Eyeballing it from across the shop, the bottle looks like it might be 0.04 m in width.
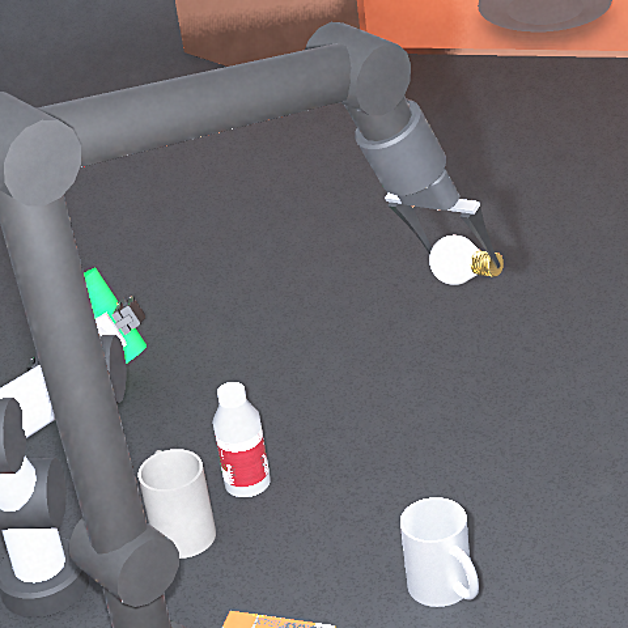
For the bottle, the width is 0.05 m.
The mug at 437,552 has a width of 0.06 m.
